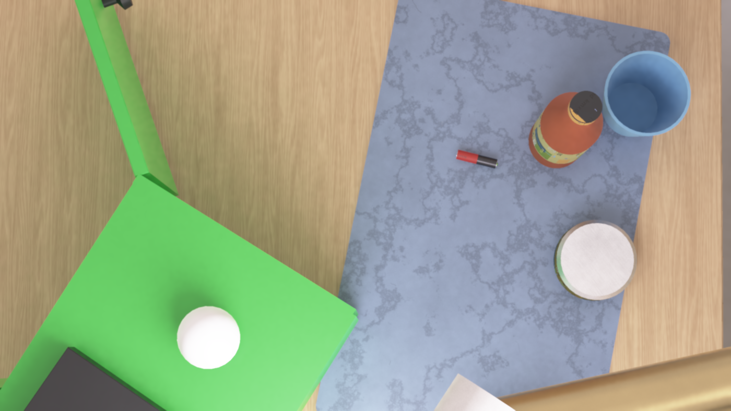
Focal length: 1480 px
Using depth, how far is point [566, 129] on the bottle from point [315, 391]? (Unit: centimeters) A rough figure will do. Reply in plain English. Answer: It's about 40 cm.
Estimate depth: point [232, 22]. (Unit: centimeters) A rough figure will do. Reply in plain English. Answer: Maybe 162 cm.
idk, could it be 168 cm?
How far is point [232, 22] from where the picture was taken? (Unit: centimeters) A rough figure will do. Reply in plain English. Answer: About 162 cm.
